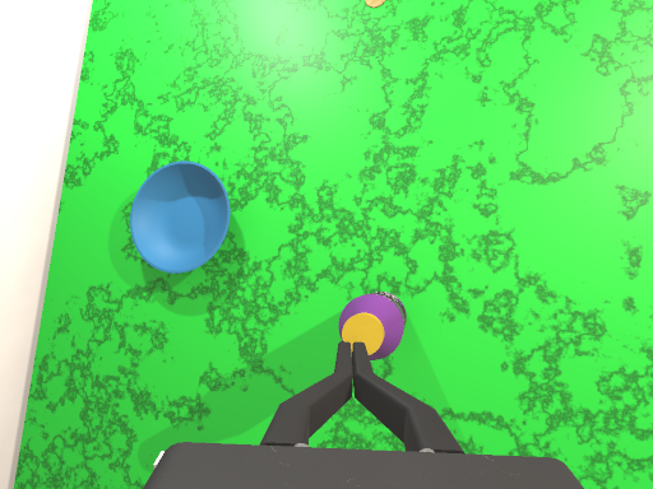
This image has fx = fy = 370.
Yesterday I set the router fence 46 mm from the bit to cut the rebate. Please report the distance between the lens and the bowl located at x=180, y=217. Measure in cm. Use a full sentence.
Measured from the camera, the bowl located at x=180, y=217 is 49.2 cm away.
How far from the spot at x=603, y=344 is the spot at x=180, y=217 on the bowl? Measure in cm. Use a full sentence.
From the spot at x=180, y=217 on the bowl to the spot at x=603, y=344 it is 50.6 cm.
